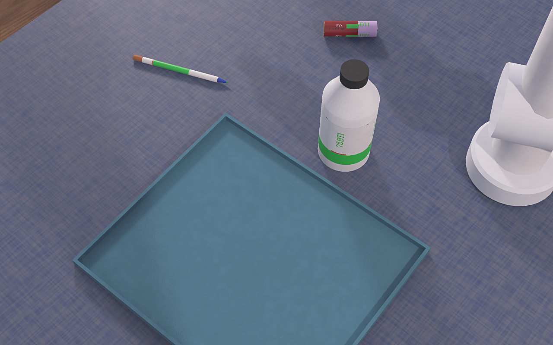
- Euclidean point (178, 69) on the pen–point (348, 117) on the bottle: 10.7 inches
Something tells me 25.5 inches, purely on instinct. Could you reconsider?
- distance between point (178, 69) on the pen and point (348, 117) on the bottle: 10.7 inches
